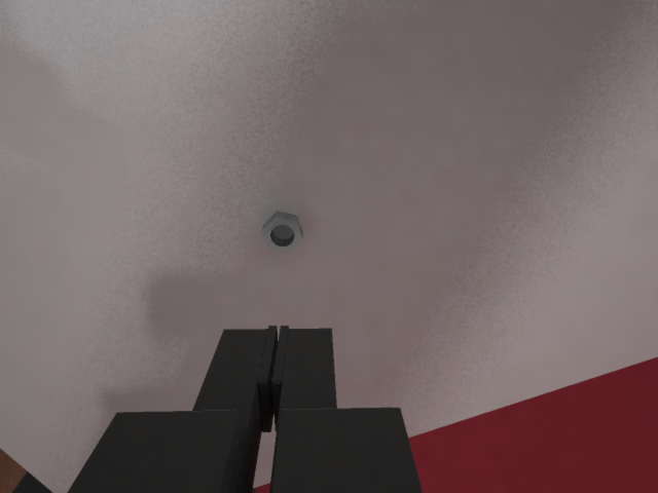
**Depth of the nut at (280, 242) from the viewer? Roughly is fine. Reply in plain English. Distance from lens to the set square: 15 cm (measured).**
The nut at (280, 242) is at a depth of 16 cm.

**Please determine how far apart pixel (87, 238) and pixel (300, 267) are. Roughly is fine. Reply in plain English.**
A string stretched from pixel (87, 238) to pixel (300, 267) would measure 10 cm.

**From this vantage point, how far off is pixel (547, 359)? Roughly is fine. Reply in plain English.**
In camera coordinates, pixel (547, 359) has a depth of 21 cm.

